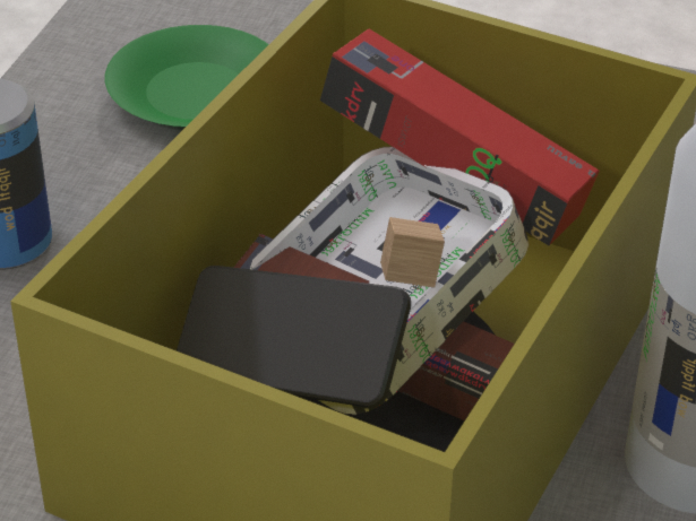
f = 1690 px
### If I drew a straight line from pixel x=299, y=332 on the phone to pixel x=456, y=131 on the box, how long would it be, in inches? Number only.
6.5

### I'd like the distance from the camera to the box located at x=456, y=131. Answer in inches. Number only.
40.6

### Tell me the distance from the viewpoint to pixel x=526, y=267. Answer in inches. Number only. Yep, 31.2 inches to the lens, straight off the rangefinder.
31.2

